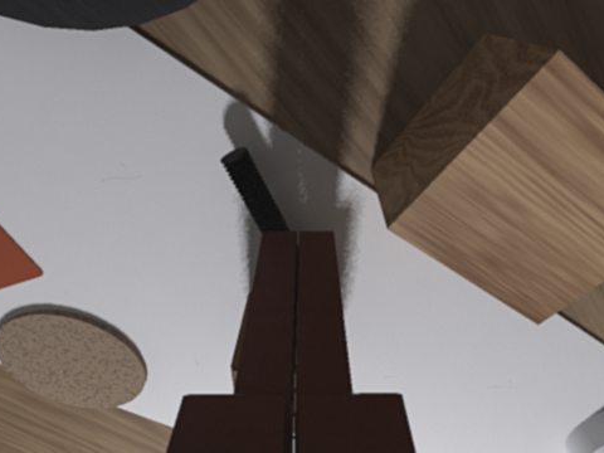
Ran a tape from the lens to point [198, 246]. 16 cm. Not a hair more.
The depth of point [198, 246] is 16 cm.
